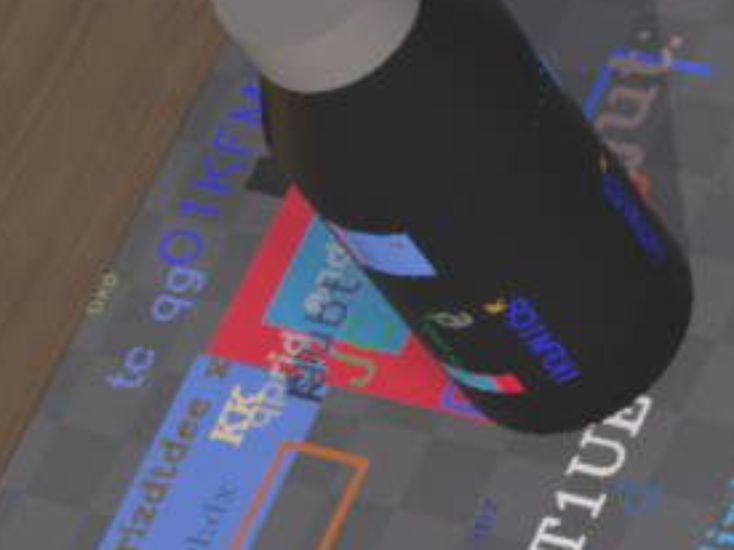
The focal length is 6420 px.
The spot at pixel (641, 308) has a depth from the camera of 1.06 m.
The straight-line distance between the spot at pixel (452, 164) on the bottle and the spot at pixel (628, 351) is 0.07 m.
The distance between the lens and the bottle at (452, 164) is 1.01 m.
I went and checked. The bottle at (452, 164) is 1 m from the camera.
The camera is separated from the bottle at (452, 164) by 1 m.
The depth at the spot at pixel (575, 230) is 1.03 m.
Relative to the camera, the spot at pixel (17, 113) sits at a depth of 2.25 m.
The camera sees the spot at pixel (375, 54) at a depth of 0.99 m.
